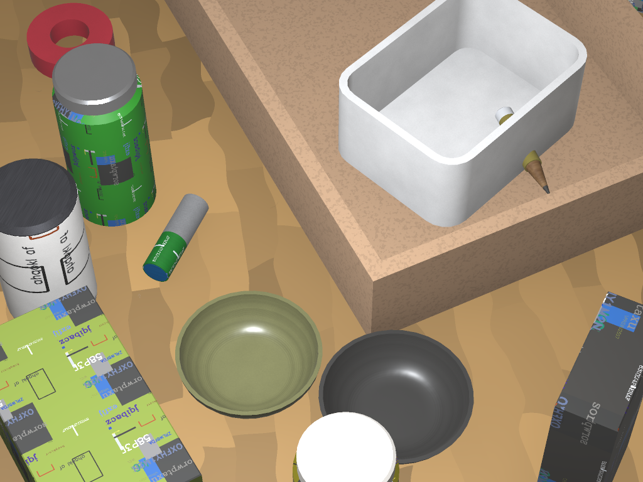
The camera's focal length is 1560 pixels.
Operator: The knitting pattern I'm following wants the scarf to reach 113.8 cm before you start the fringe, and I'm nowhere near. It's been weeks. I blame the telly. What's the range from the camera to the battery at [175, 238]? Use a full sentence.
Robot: The battery at [175, 238] has a depth from the camera of 114.7 cm.
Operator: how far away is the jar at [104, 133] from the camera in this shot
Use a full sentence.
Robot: The jar at [104, 133] has a depth from the camera of 108.6 cm.
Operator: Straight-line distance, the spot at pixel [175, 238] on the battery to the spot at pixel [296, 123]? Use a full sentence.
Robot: Between the spot at pixel [175, 238] on the battery and the spot at pixel [296, 123], the distance is 15.4 cm.
